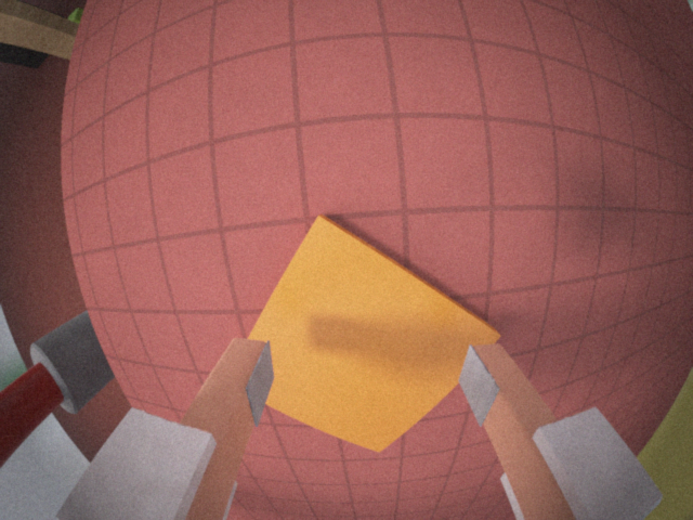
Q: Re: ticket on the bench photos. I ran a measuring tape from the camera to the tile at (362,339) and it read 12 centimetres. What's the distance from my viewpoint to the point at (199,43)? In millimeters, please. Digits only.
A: 92
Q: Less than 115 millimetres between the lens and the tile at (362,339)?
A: No
